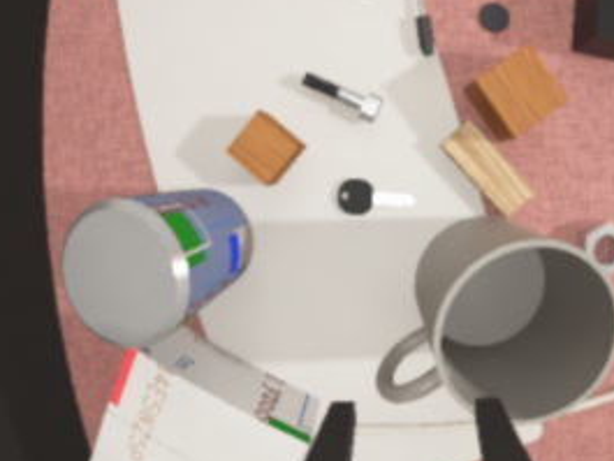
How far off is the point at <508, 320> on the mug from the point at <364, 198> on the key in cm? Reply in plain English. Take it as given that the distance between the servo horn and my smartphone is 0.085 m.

It comes to 12.3 centimetres.

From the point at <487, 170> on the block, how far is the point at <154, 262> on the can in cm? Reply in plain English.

About 19.6 centimetres, straight-line.

